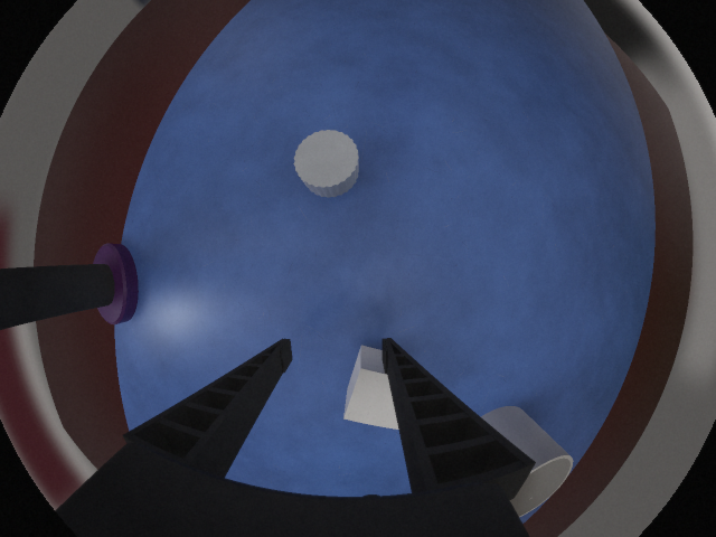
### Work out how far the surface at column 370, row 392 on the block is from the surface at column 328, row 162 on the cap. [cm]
roughly 14.7 cm

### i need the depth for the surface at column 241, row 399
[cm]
roughly 7.4 cm

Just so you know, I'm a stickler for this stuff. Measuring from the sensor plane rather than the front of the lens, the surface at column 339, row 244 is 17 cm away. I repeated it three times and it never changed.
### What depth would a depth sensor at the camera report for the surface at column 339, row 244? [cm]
17 cm

